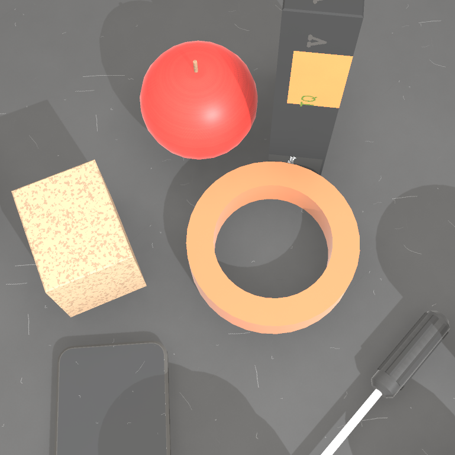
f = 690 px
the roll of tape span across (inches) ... 4.3
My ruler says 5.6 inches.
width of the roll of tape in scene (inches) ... 5.6
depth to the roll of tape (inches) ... 23.3
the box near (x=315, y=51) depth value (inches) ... 17.4
